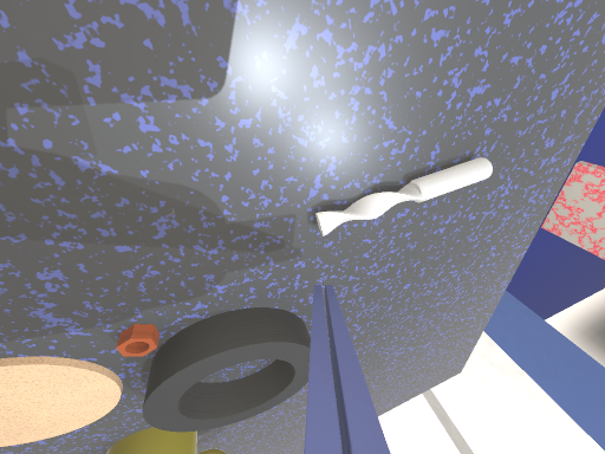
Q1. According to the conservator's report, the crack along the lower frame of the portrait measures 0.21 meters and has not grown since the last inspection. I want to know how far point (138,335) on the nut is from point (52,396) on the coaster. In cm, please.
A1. 6.8 cm.

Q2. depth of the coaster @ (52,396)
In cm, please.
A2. 12.8 cm.

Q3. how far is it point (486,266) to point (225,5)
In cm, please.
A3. 27.6 cm.

